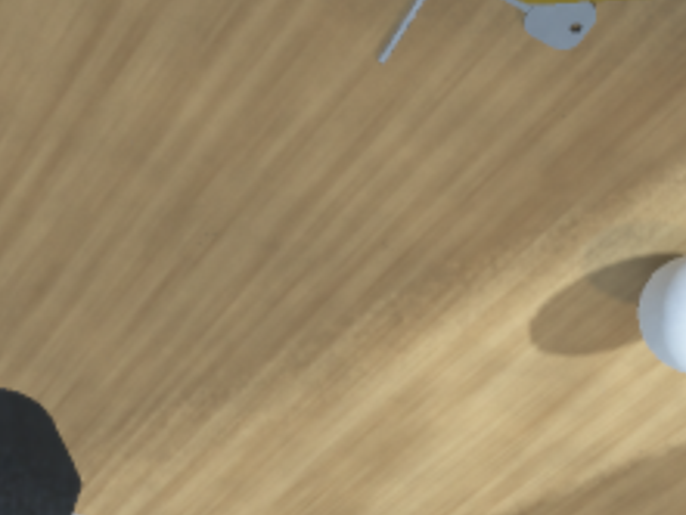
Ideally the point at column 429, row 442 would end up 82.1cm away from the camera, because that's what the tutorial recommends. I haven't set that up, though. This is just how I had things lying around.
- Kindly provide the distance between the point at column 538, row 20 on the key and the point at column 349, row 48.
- 6.5cm
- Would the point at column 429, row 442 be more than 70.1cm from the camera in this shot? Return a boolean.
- False
